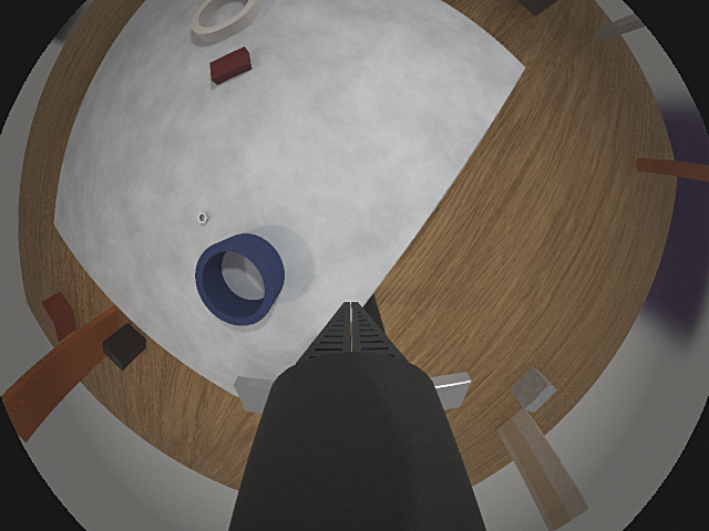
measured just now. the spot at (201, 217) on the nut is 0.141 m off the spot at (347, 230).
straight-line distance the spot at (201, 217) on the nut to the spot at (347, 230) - 0.141 m
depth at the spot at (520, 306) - 0.997 m
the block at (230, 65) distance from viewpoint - 0.136 m
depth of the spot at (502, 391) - 1.193 m
